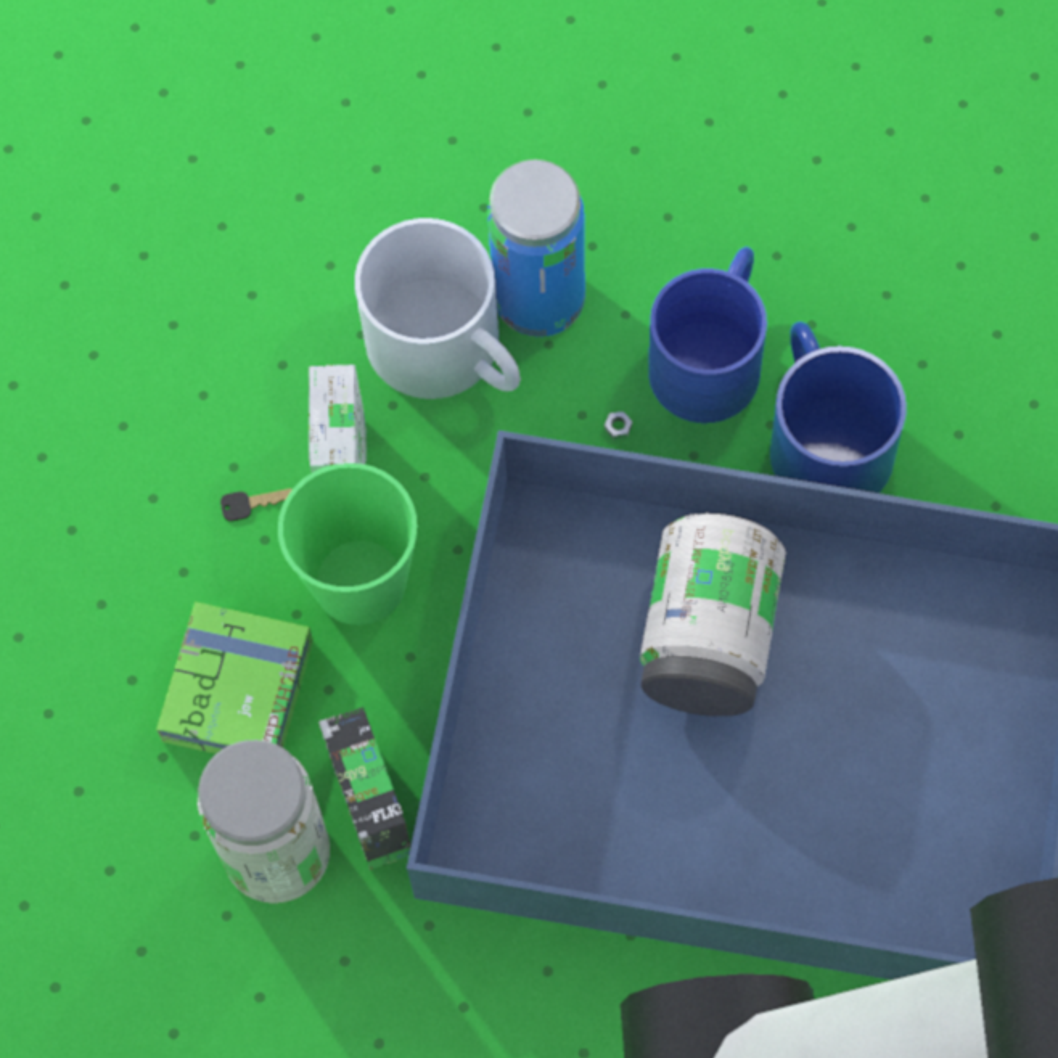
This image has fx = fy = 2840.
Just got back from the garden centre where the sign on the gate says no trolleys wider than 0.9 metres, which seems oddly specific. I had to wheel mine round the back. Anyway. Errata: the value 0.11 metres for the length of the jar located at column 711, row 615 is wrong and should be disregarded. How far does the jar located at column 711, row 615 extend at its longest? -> 0.13 metres
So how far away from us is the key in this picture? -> 1.91 metres
